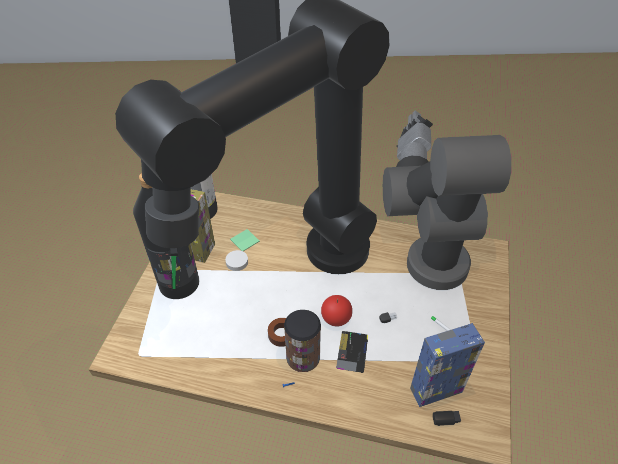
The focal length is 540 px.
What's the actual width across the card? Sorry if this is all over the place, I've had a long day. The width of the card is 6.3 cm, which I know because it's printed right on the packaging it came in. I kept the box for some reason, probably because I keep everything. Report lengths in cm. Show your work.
True size = 6.3 cm (given)
So the width is 6.3 cm.
